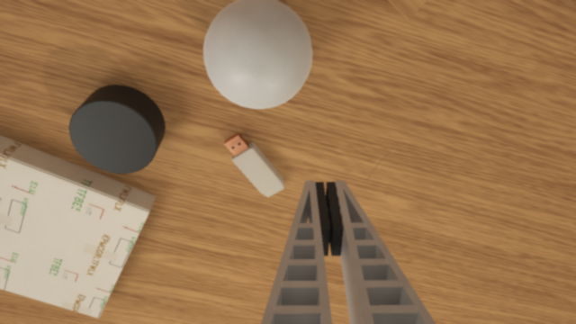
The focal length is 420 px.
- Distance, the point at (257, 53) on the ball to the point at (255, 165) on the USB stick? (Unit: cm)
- 10 cm
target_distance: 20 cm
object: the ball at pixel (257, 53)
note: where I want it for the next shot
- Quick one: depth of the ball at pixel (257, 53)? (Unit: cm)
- 19 cm
